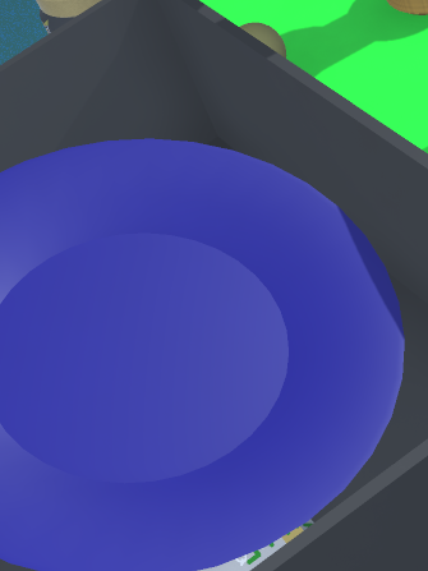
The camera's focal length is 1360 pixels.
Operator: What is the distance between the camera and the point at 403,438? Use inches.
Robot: about 25.2 inches
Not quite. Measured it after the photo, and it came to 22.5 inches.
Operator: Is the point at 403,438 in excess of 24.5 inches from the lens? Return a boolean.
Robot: false
